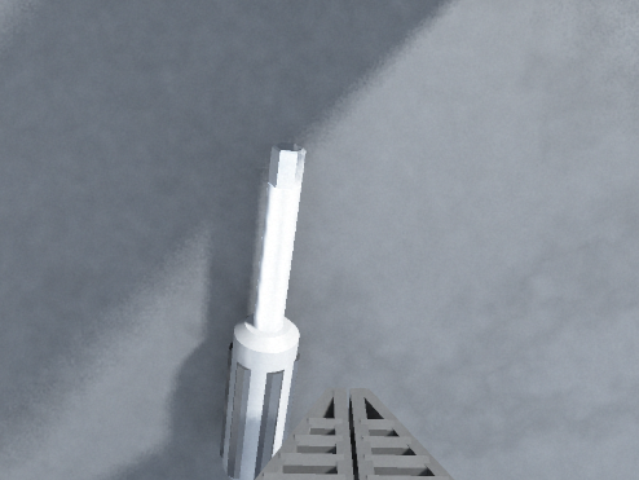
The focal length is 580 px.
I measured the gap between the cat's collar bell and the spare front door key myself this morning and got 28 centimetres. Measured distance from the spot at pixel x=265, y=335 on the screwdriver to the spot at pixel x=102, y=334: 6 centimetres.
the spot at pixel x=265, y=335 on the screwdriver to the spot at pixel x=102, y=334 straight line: 6 centimetres.
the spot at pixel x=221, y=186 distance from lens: 17 centimetres.
